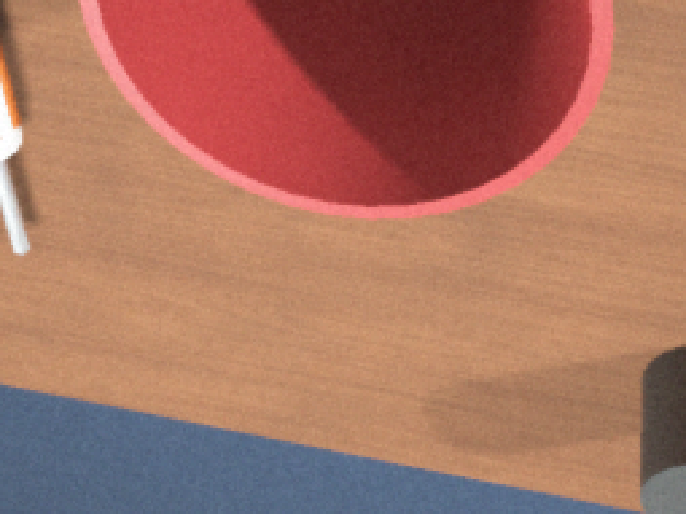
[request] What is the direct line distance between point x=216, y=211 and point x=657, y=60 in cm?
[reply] 14.3
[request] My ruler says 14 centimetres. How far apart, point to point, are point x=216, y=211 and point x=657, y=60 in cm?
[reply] 14
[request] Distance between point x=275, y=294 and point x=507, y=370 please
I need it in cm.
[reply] 8
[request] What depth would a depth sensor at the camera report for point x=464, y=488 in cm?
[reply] 213.9
